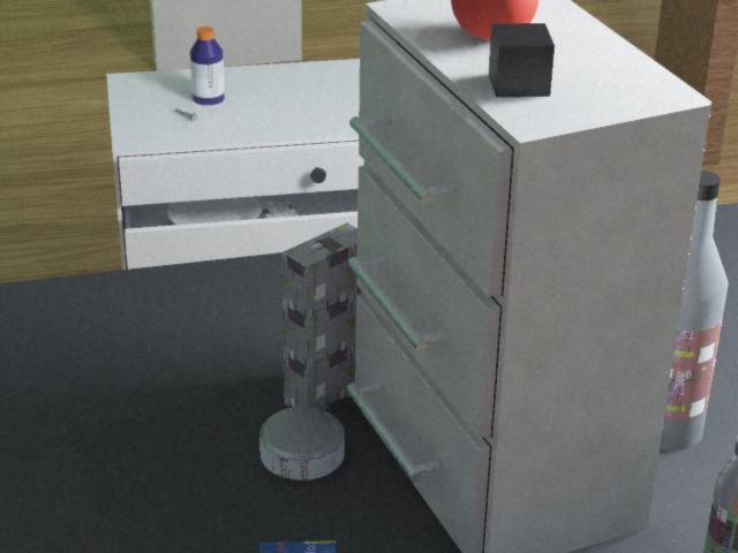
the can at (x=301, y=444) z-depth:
1.54 m
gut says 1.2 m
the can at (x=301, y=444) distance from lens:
1.54 m
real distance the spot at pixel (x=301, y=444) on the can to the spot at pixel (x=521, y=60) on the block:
0.49 m
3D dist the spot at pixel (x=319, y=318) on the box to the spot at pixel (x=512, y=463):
0.3 m
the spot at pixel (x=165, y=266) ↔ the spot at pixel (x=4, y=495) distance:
0.44 m
